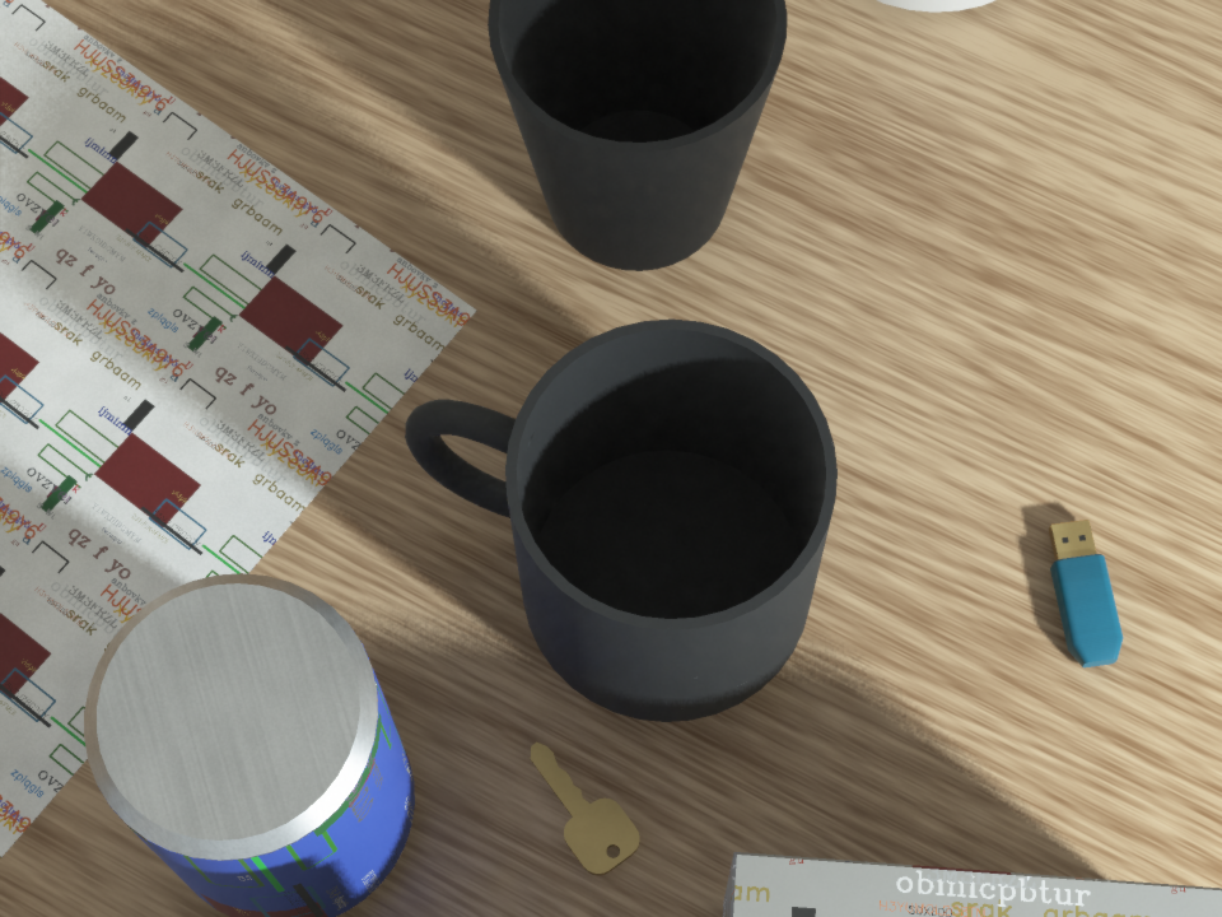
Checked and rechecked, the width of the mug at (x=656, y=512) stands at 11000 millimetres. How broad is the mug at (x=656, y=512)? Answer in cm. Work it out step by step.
11000 millimetres can't be right, so I'll go by the picture.
Depth ≈ 62.0 cm
Edges: (522, 592), (815, 400)
Apparent span = sqrt((815 - 522)^2 + (592 - 400)^2) = 350 px
Focal length ≈ 2260 px
Actual span = depth * apparent span / focal length = 62.0 * 350 / 2260 = 9.6 cm
